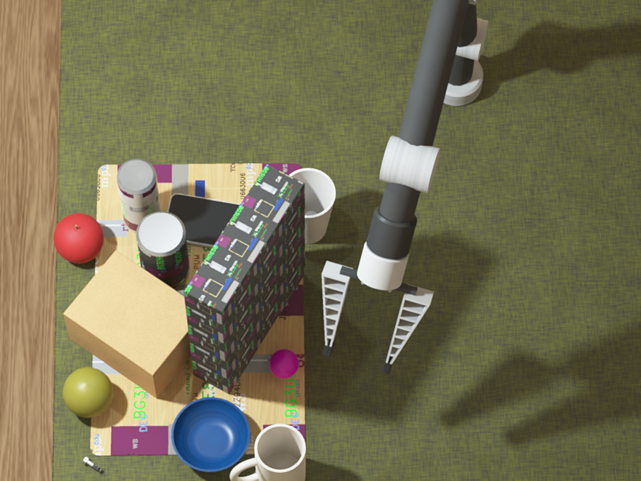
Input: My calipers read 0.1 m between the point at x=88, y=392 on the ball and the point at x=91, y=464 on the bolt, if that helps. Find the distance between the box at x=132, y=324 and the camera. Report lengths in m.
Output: about 3.21 m
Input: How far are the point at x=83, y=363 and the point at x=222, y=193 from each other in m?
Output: about 0.32 m
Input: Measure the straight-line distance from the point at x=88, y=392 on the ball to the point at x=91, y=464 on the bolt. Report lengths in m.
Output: 0.1 m
